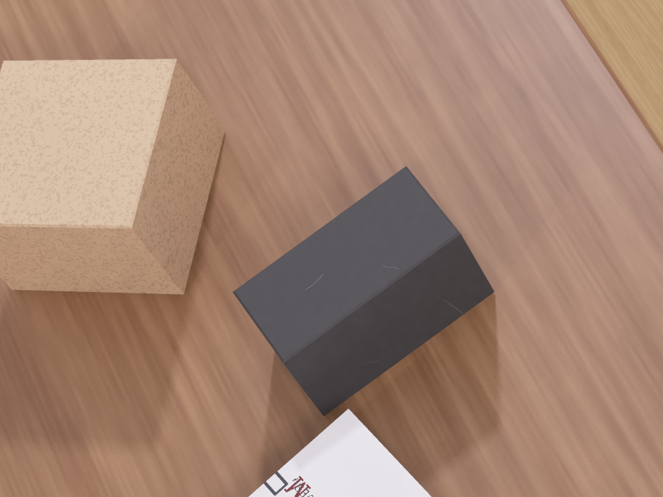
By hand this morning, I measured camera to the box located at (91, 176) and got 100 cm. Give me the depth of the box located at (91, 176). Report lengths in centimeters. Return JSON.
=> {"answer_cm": 100}
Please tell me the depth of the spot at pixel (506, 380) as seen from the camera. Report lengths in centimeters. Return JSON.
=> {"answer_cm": 96}
